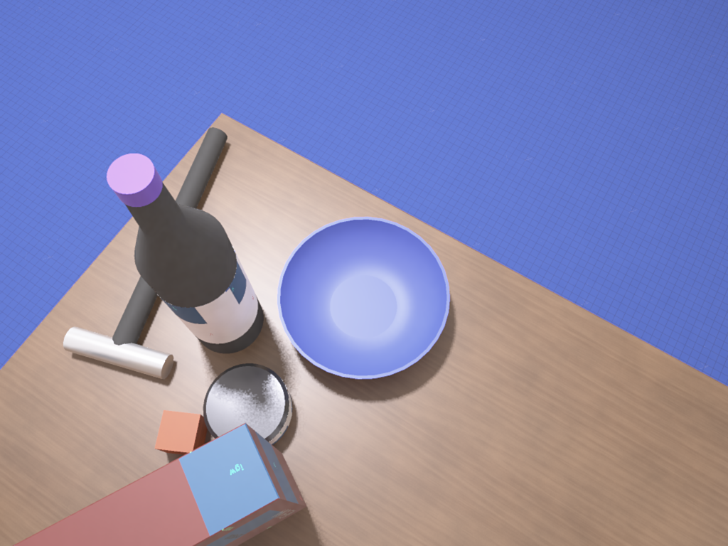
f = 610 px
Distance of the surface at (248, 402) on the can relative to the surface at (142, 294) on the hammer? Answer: roughly 170 millimeters
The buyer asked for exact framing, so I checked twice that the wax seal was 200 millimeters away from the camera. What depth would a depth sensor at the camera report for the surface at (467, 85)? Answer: About 1918 millimeters from the camera.
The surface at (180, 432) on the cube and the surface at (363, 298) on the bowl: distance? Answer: 233 millimeters
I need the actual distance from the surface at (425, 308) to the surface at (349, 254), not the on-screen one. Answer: That's roughly 106 millimeters.
